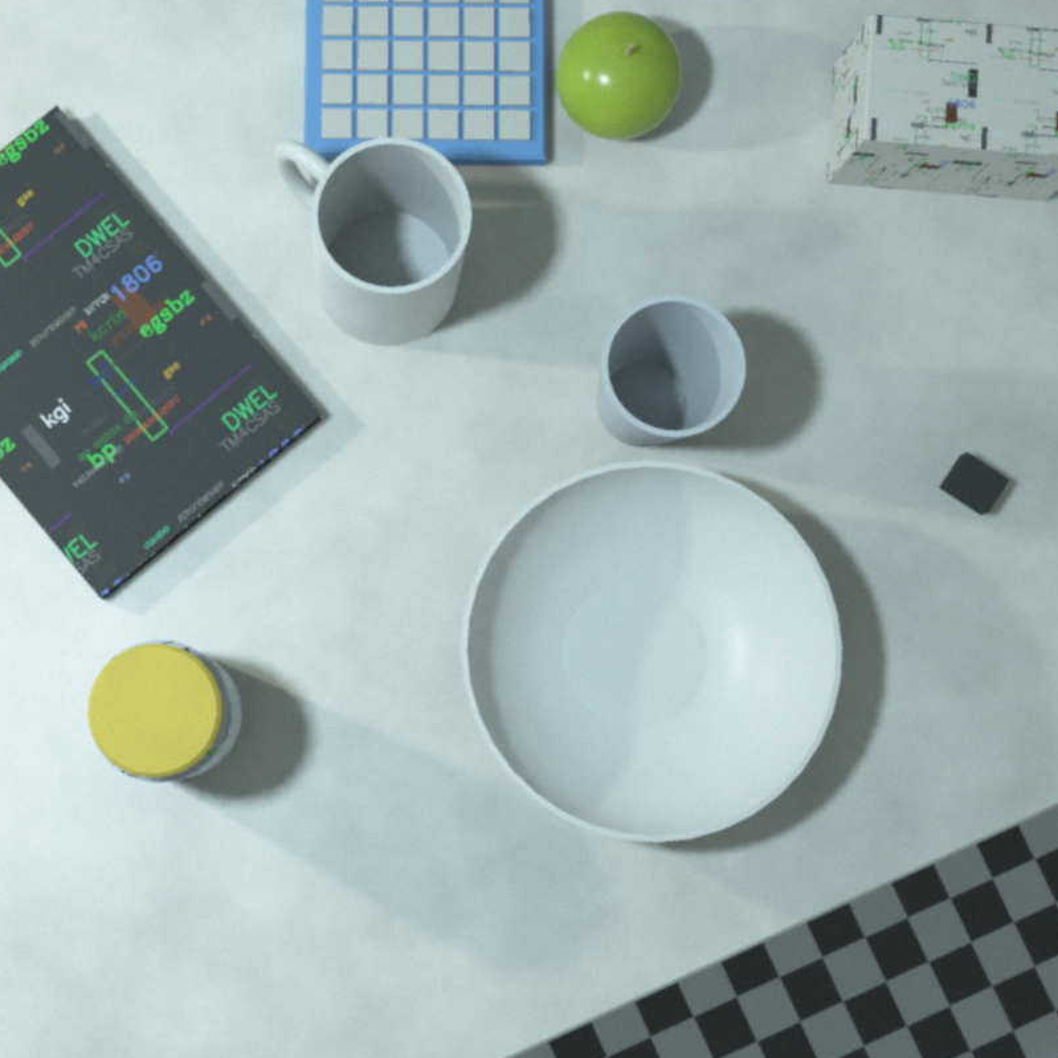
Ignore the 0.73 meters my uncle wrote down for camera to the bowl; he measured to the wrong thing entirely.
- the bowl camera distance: 0.92 meters.
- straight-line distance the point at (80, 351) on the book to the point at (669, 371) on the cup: 0.313 meters.
